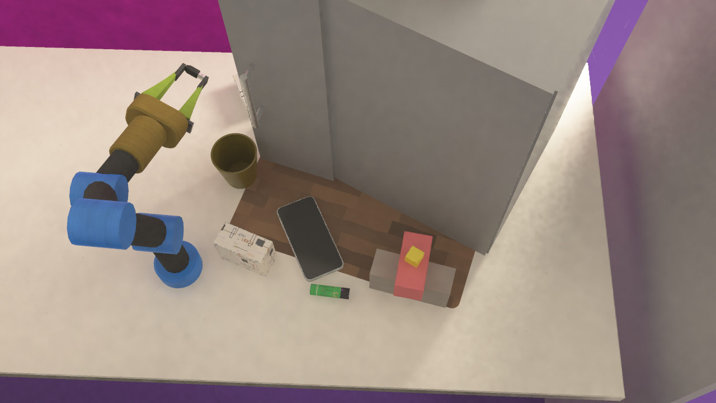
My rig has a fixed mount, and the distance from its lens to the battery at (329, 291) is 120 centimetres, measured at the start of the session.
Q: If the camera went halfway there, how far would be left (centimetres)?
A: That would be 60 centimetres.
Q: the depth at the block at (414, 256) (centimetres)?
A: 108.9 centimetres.
